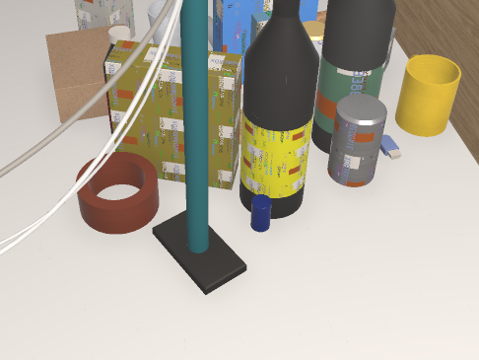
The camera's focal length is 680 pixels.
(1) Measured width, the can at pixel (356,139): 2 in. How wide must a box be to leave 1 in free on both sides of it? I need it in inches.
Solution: 4 in.
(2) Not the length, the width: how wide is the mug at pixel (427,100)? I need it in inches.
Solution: About 2.4 in.
